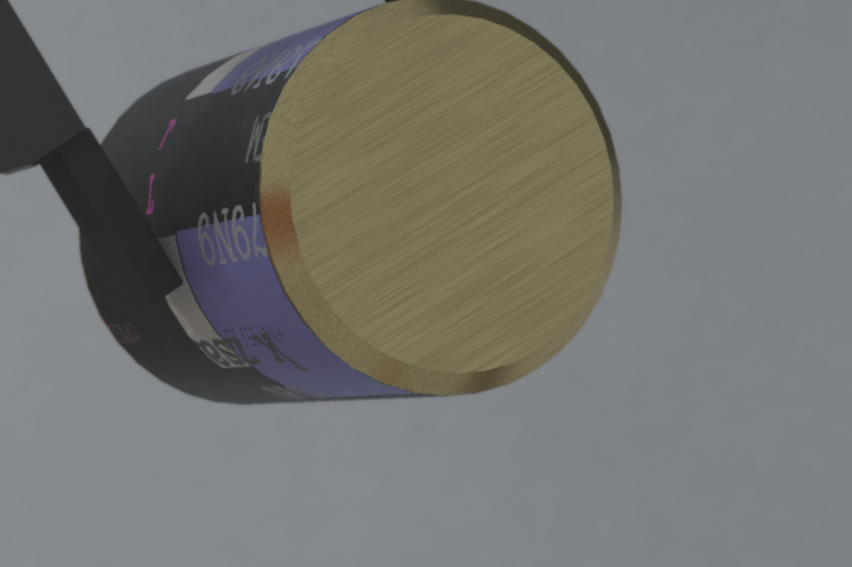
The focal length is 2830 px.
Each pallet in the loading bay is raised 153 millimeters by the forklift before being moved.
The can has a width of 97 millimeters.
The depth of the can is 511 millimeters.
